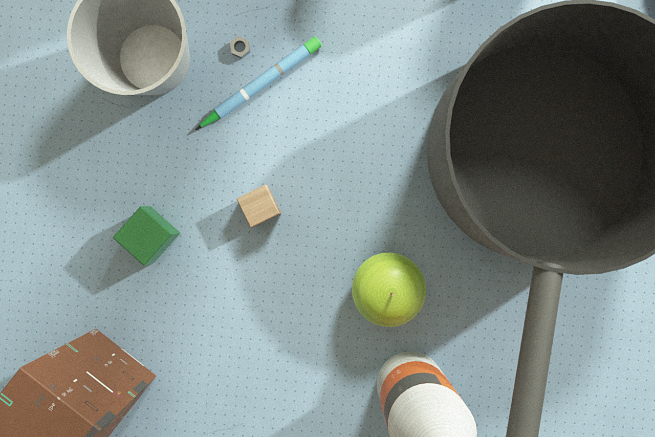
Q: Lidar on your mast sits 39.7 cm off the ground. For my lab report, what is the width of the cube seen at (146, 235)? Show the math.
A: Distance ≈ 58.9 cm
Edges: (128, 219), (164, 251)
Apparent span = √((164 - 128)² + (251 - 219)²) = 48 px
Focal length ≈ 700 px
Physical span = distance · apparent span / focal length = 58.9 · 48 / 700 = 4.0 cm
